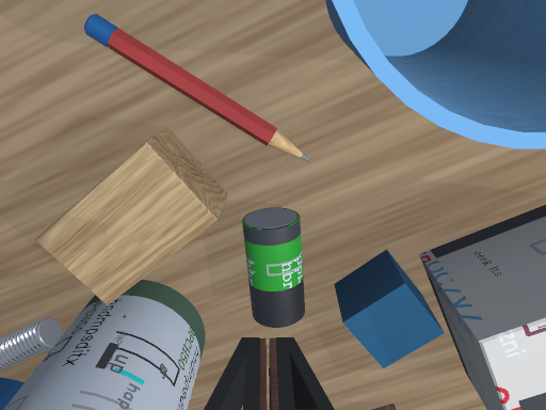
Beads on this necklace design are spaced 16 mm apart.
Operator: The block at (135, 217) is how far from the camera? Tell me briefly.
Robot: The block at (135, 217) is at a depth of 160 mm.
